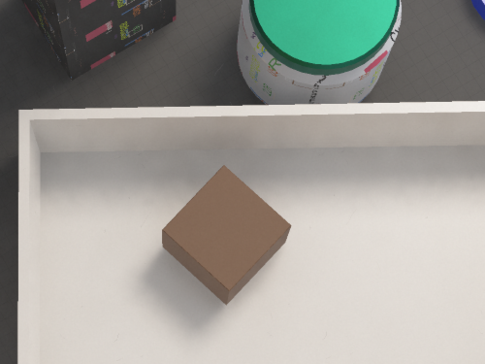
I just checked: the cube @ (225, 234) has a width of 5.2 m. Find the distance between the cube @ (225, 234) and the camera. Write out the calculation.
5.2 m can't be right, so I'll go by the picture.
Actual size ≈ 5.2 cm
Edges: (189, 201), (260, 267)
Size in pixels = √((260 - 189)² + (267 - 201)²) = 97 px
Focal length ≈ 1620 px
Depth = focal length · actual size / size in pixels = 1620 · 5.2 / 97 = 86.8 cm
